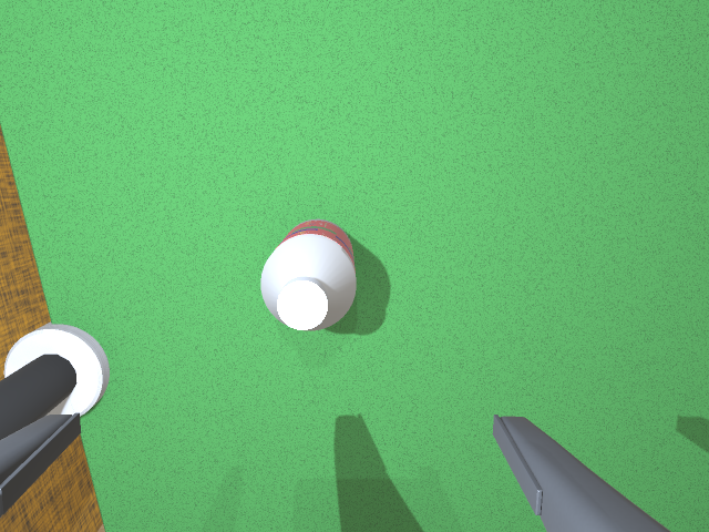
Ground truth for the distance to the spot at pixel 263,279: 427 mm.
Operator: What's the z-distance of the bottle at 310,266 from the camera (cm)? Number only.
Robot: 39.8
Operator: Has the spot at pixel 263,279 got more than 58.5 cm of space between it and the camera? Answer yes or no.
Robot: No.
